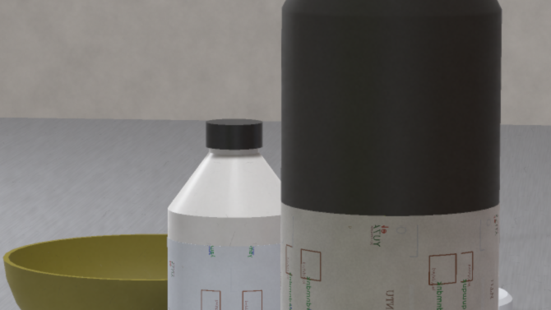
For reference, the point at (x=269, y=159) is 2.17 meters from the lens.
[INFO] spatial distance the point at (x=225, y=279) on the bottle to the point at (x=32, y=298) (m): 0.13
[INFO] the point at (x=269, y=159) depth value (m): 2.17
